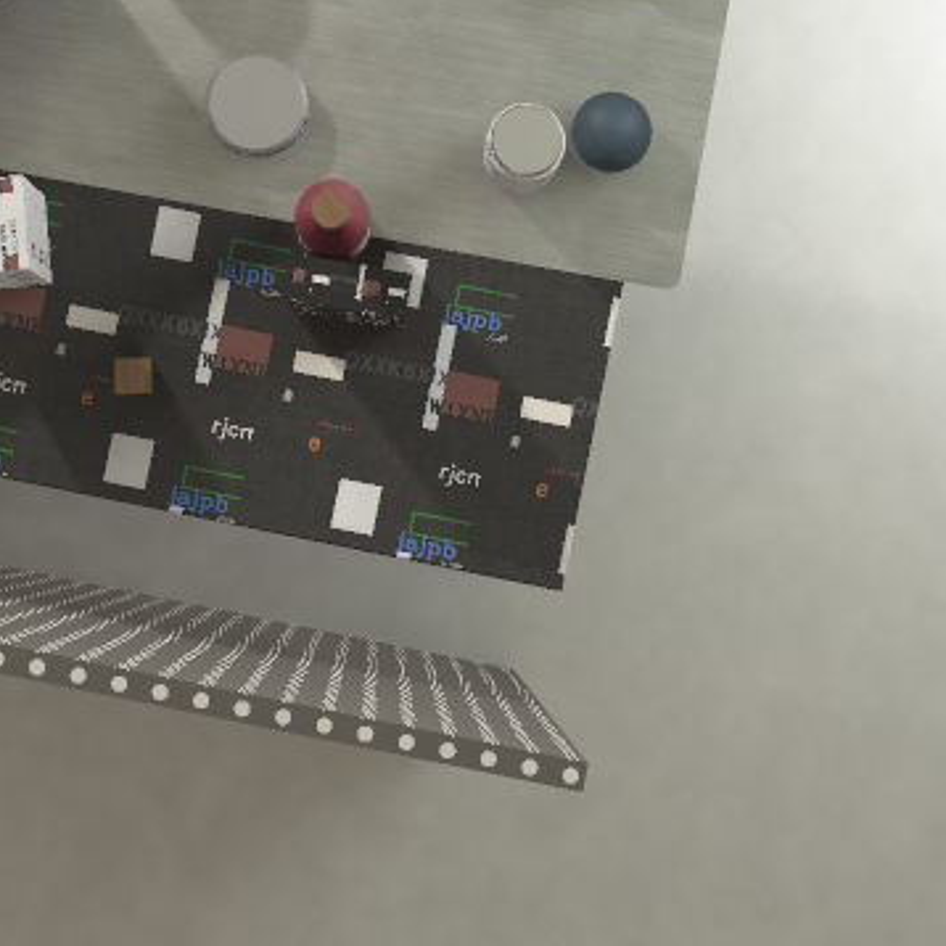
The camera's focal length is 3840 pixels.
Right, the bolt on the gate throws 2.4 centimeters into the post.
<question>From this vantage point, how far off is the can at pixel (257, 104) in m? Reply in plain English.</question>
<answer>Close to 3.16 m.</answer>
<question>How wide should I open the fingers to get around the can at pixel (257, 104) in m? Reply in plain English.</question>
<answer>Just about 0.08 m.</answer>
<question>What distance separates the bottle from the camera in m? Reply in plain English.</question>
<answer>Around 2.96 m.</answer>
